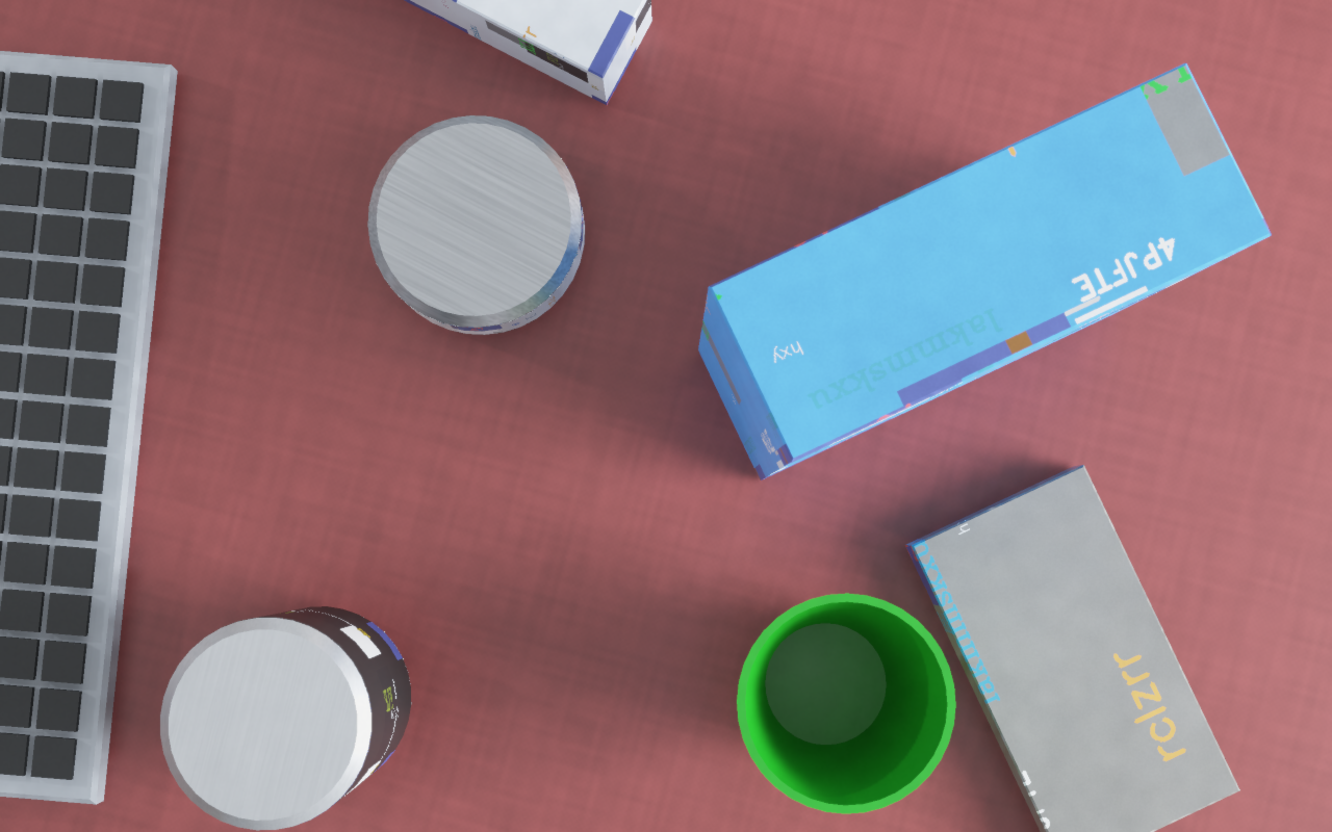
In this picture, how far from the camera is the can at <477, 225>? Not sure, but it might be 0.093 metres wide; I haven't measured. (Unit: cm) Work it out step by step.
Real span ≈ 8.7 cm
Endpoints: (400, 146), (555, 302)
Span in the image = sqrt((555 - 400)^2 + (302 - 146)^2) = 220 px
Focal length ≈ 1850 px
Distance = focal length * real span / span in the image = 1850 * 8.7 / 220 = 73.2 cm
